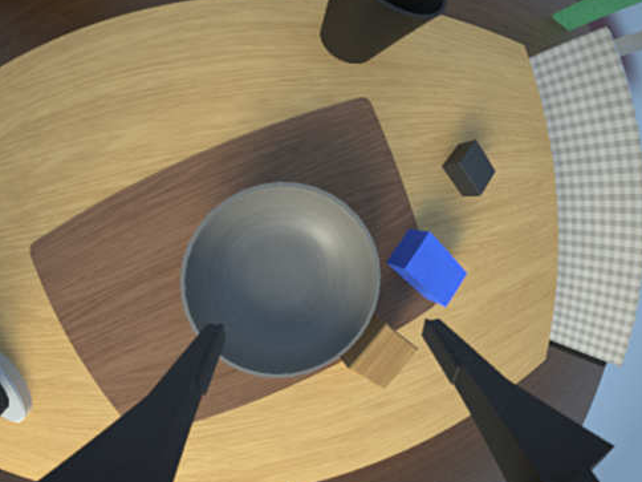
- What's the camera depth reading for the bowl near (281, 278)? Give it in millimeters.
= 220
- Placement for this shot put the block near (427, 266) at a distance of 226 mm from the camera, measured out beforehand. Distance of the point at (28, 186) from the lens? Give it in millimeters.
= 151
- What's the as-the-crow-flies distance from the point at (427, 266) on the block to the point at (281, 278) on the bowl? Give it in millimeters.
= 120
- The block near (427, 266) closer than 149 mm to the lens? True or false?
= False
